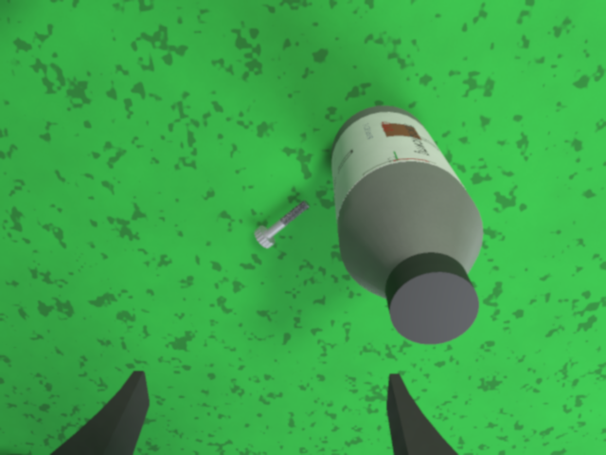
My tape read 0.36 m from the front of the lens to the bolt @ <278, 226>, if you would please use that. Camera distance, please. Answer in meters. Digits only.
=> 0.36
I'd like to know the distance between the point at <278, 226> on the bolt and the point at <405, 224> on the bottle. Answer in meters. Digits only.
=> 0.159
